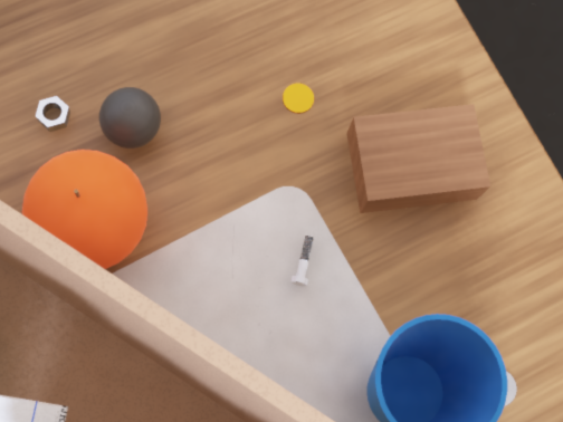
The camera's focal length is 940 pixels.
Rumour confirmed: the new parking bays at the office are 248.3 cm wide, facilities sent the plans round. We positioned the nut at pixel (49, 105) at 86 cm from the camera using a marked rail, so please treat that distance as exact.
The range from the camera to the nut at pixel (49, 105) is 86 cm.
